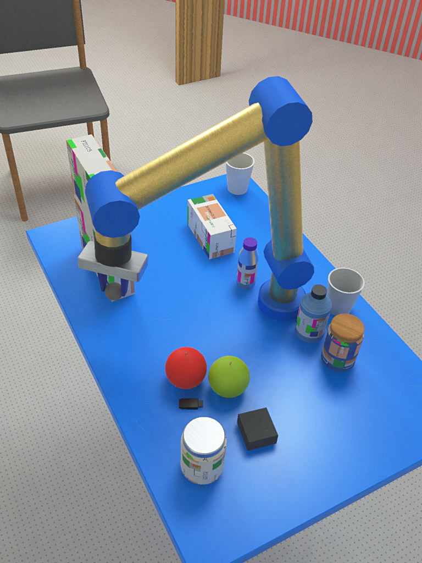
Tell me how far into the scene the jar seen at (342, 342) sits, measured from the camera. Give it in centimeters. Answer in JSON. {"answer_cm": 117.7}
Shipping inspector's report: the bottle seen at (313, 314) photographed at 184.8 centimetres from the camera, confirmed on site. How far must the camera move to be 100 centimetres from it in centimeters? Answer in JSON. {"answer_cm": 84.8}
